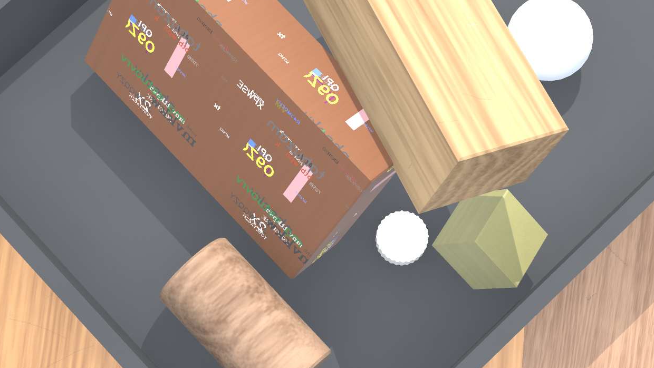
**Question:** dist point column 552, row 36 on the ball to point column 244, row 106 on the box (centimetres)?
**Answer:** 17 centimeters

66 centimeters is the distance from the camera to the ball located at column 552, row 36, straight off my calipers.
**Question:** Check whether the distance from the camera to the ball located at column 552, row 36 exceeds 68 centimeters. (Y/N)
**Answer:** N

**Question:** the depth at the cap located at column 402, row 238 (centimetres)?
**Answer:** 67 centimeters

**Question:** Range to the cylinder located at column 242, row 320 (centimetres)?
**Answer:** 63 centimeters

